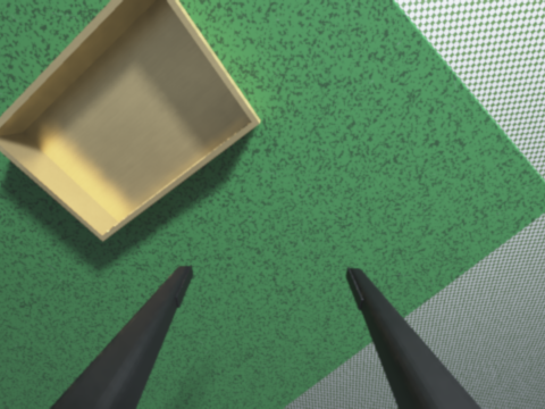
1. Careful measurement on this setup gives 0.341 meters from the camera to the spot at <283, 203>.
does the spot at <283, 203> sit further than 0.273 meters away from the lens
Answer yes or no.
Yes.
